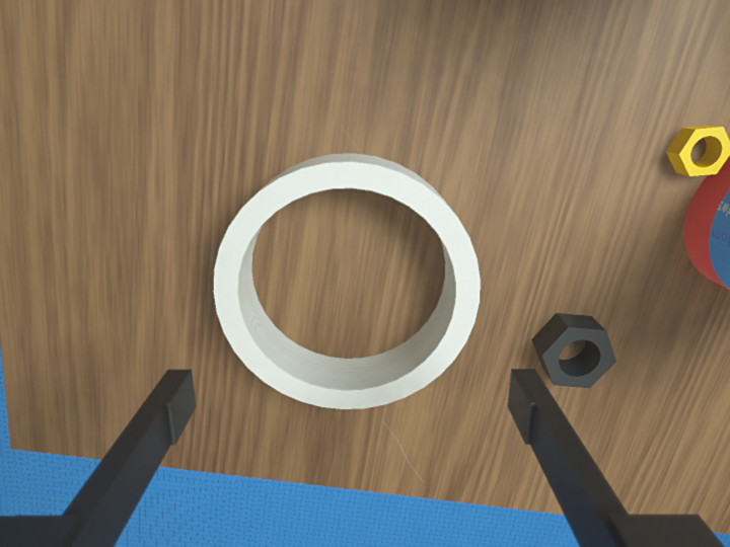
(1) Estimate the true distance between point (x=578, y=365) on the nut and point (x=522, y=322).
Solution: 29 millimetres.
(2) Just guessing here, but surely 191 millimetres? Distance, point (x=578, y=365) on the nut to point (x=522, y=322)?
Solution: 29 millimetres.
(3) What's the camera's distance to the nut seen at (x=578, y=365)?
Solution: 206 millimetres.
